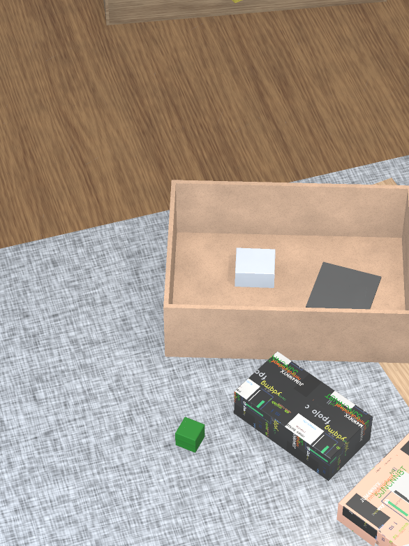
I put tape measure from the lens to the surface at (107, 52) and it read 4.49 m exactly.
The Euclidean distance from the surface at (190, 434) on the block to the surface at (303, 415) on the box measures 0.17 m.
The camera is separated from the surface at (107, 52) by 4.49 m.
